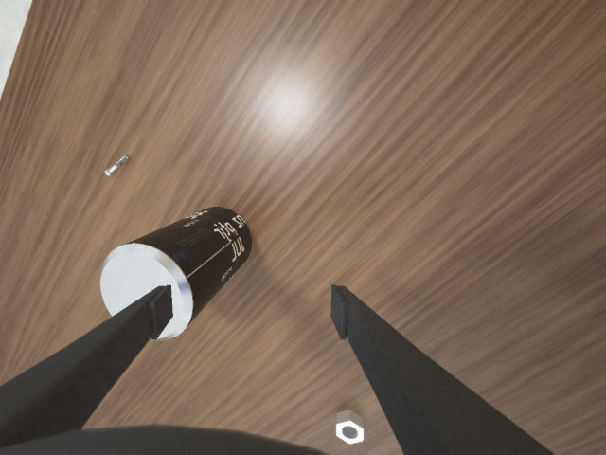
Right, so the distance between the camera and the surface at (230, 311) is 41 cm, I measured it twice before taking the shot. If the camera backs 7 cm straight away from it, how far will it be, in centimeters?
48 cm
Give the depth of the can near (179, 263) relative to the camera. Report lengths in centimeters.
about 22.1 cm
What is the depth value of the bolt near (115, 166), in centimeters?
about 36.8 cm
